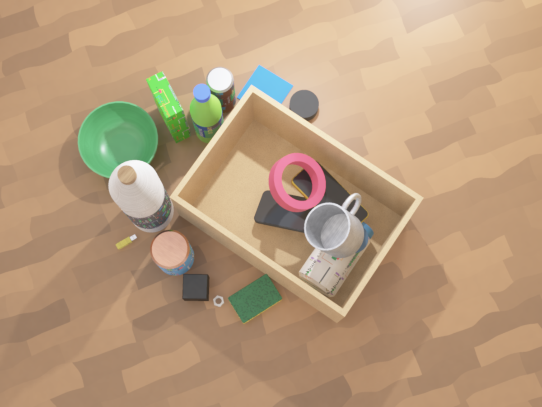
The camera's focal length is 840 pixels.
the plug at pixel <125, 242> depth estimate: 166 cm.
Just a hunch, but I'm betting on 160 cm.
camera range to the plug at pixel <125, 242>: 166 cm.
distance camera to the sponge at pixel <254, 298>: 162 cm.
